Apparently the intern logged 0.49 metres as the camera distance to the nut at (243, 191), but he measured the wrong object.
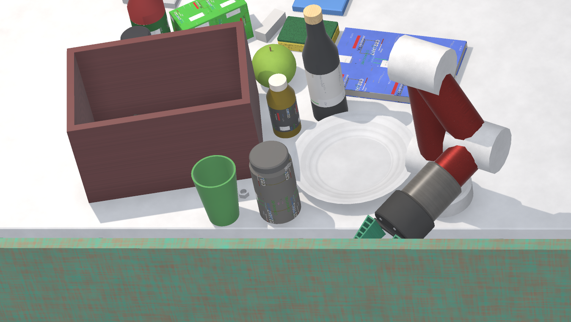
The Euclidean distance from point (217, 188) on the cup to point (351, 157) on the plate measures 0.26 metres.
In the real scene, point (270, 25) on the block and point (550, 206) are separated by 0.66 metres, point to point.
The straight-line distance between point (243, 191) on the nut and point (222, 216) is 0.08 metres.
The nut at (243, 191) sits 3.44 metres from the camera.
